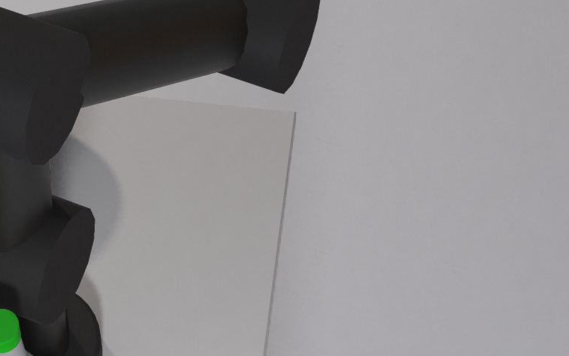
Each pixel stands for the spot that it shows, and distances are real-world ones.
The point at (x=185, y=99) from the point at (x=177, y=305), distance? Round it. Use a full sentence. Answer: The vector from the point at (x=185, y=99) to the point at (x=177, y=305) has a length of 104 centimeters.
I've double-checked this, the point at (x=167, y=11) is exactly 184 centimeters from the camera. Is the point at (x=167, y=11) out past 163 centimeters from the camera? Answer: yep
